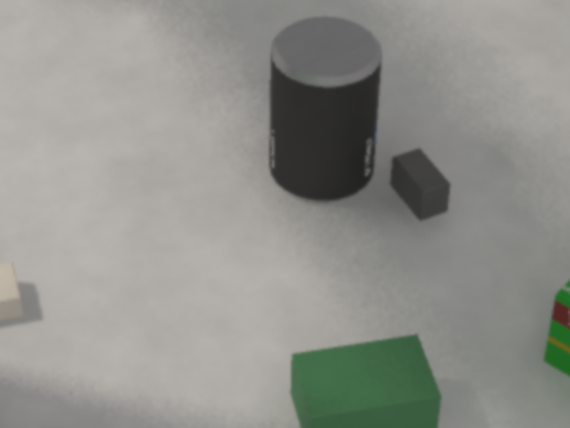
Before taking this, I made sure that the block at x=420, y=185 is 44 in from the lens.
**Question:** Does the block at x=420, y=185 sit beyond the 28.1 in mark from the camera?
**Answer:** Yes.

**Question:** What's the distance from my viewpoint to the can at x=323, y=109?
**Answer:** ~42.7 in.

